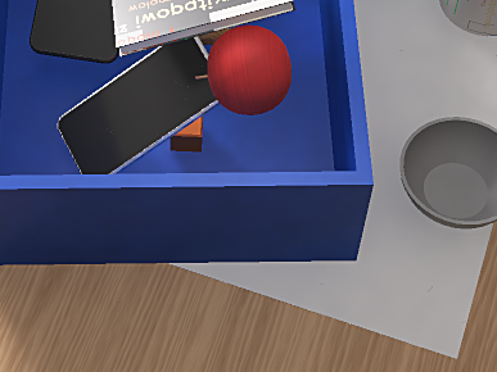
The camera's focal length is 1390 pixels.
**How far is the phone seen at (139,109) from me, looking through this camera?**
Estimated at 1120 millimeters.

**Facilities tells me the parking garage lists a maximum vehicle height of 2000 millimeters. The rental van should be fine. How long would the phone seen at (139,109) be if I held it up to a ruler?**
My estimate is 136 millimeters.

